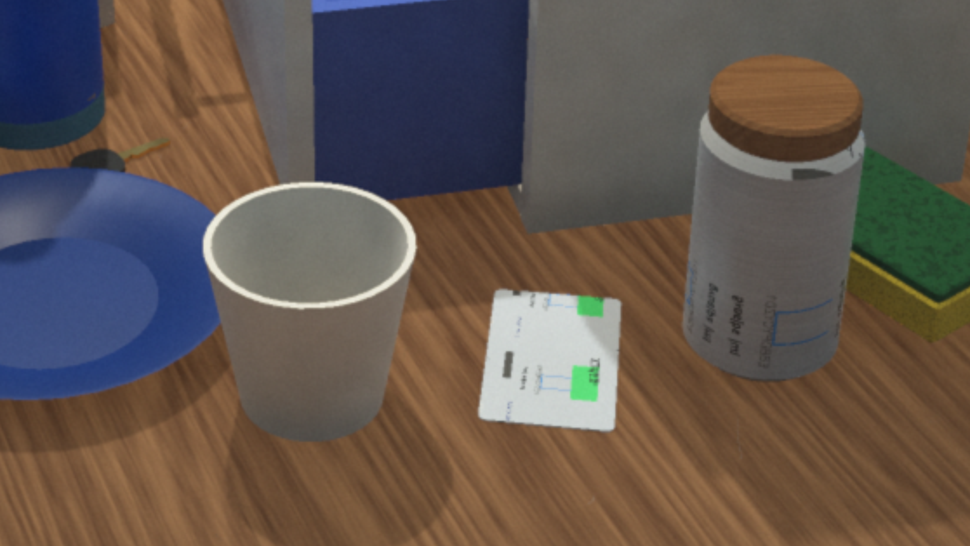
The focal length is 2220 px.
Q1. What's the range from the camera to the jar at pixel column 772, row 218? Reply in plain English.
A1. About 33.8 inches.

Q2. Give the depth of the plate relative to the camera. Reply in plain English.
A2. Somewhere near 38 inches.

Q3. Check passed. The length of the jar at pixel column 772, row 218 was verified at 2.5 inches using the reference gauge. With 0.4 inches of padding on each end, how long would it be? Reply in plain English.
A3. Going by the figure you gave, it's 3.3 inches.

